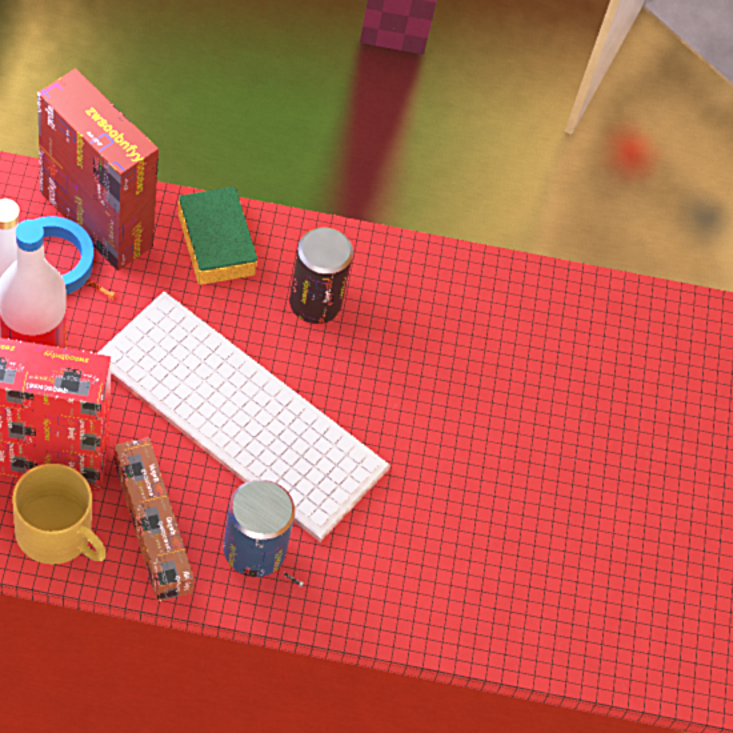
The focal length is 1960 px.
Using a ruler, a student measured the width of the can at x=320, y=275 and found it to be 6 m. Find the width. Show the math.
6 m can't be right, so I'll go by the picture.
Depth ≈ 234.2 cm
Opposite edges: (294, 270), (347, 281)
Span in the image = √((347 - 294)² + (281 - 270)²) = 54 px
Real span = depth · span in the image / focal length = 234.2 · 54 / 1960 = 6.5 cm
